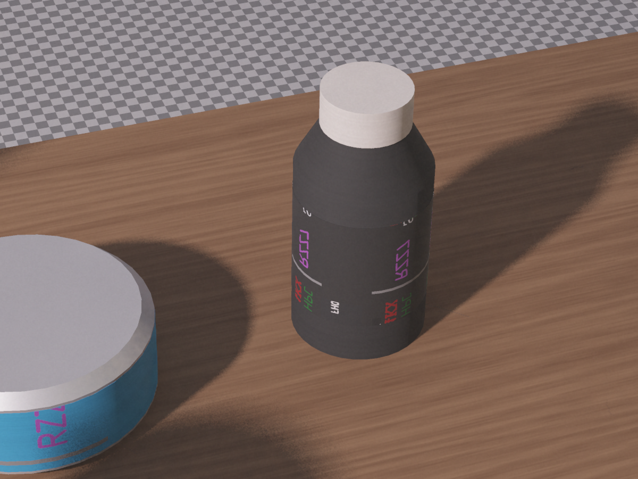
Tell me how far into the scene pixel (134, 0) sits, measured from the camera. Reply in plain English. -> The range from the camera to pixel (134, 0) is 240.9 centimeters.
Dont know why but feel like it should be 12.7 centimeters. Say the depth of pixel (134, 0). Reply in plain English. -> Pixel (134, 0) has a depth from the camera of 240.9 centimeters.
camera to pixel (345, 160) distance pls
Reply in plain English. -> Pixel (345, 160) has a depth from the camera of 57.2 centimeters.
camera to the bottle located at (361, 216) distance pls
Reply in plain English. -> The distance from the camera to the bottle located at (361, 216) is 57.6 centimeters.
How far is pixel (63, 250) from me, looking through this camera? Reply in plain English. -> Pixel (63, 250) is at a depth of 60.1 centimeters.
